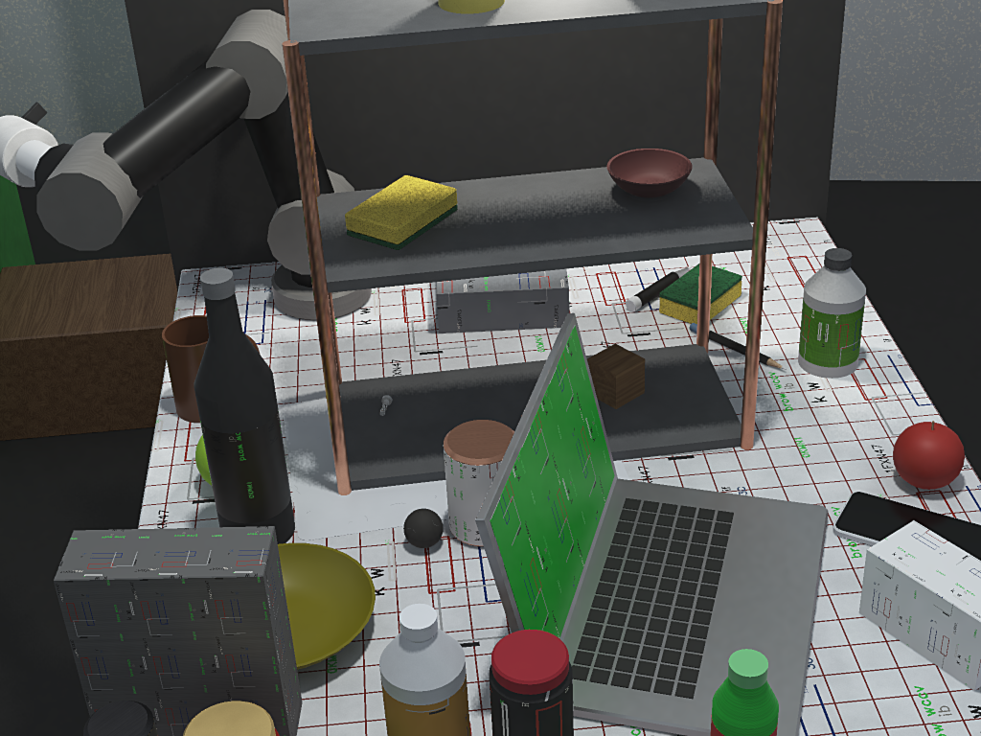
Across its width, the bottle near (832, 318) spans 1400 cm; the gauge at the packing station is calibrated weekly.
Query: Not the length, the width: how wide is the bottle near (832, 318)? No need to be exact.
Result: Roughly 7 cm. The 1400 cm figure must have the wrong number or unit.
